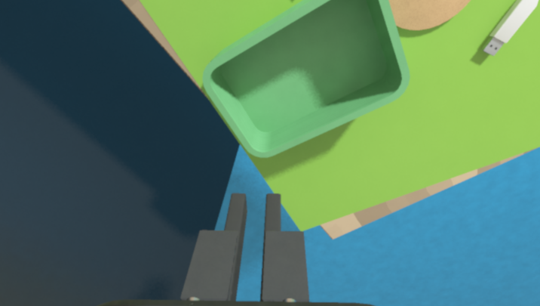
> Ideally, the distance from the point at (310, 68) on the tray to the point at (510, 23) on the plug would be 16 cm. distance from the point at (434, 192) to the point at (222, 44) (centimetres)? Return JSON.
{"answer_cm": 29.3}
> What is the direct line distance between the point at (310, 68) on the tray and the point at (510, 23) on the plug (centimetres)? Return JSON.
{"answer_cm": 16.9}
